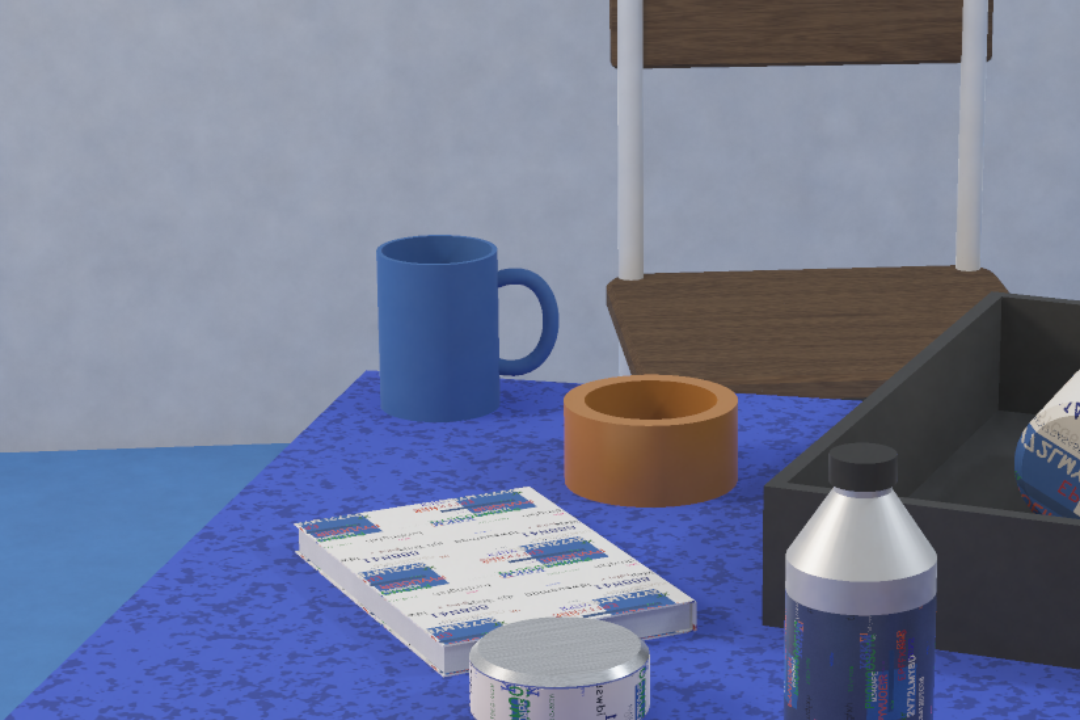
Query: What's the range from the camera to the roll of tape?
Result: Approx. 1.9m.
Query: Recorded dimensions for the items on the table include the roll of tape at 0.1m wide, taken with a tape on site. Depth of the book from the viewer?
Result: Approx. 1.8m.
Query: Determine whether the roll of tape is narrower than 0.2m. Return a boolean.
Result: True
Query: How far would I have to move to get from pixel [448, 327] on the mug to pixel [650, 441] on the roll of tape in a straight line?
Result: Approx. 0.2m.
